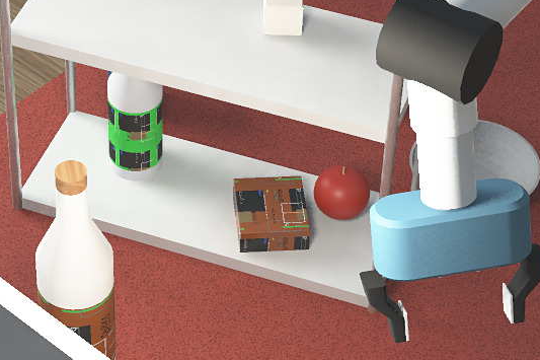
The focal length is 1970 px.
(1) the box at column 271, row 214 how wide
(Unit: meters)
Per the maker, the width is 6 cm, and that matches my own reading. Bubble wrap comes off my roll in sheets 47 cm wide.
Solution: In reality, the box at column 271, row 214 is 0.06 m wide.
